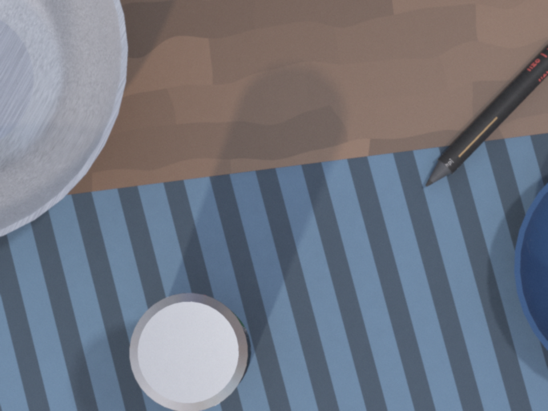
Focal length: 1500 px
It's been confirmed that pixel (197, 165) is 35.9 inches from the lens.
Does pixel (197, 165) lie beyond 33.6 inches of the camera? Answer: yep
